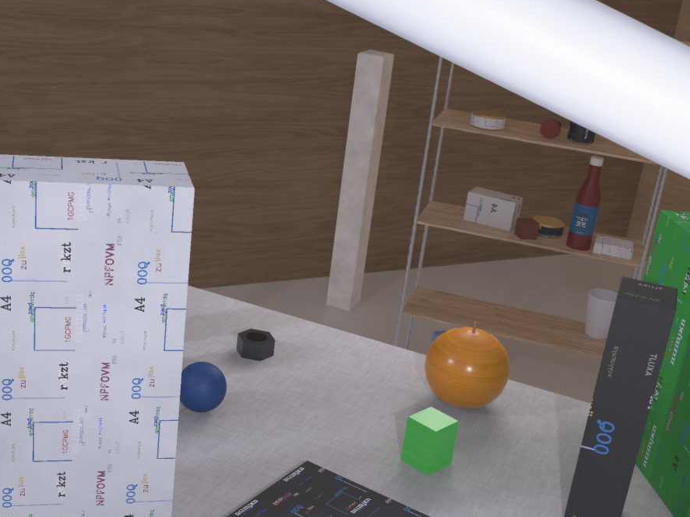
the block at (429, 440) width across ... 40mm
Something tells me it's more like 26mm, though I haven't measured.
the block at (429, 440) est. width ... 40mm
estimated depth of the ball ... 865mm
